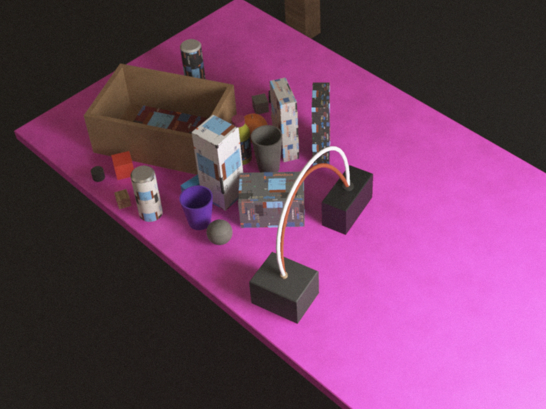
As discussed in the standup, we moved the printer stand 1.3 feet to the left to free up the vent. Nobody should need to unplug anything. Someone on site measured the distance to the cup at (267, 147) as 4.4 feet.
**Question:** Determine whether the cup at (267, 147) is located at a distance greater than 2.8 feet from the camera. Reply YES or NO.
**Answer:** YES.

